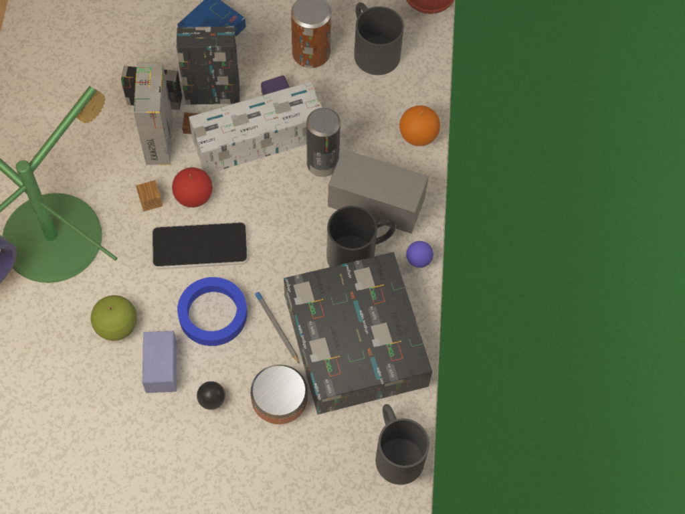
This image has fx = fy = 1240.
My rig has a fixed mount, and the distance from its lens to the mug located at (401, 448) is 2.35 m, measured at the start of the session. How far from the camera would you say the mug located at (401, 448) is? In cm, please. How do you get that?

Depth = 235.0 cm (given)
No estimate is needed, so the answer is 235.0 cm.
